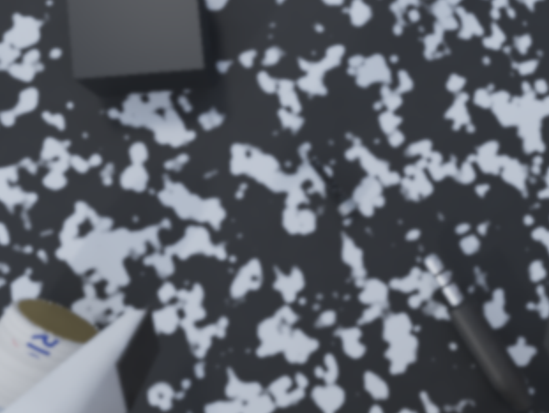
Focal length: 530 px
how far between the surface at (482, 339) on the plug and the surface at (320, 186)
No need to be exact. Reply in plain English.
Roughly 6 cm in a straight line.
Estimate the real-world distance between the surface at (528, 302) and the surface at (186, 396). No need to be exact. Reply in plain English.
Estimated: 9 cm.
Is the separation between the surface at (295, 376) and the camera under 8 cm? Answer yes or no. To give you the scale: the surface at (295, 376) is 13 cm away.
No.
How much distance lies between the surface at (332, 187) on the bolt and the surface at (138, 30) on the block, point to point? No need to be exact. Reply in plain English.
I get 6 cm.
